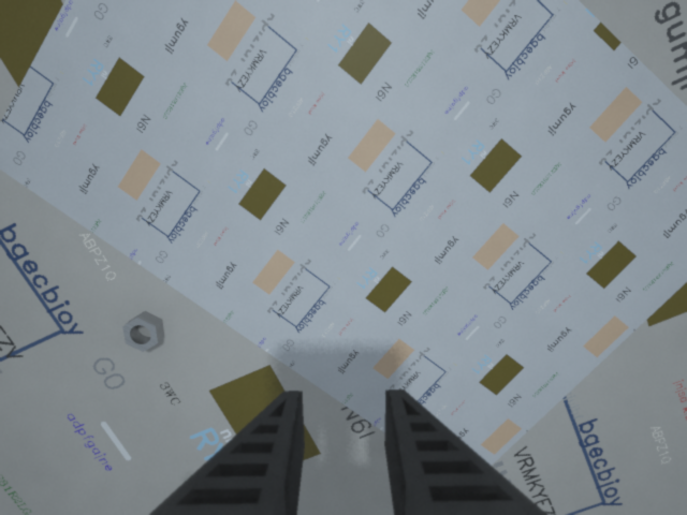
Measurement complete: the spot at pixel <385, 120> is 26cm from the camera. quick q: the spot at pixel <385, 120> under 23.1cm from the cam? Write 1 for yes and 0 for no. 0
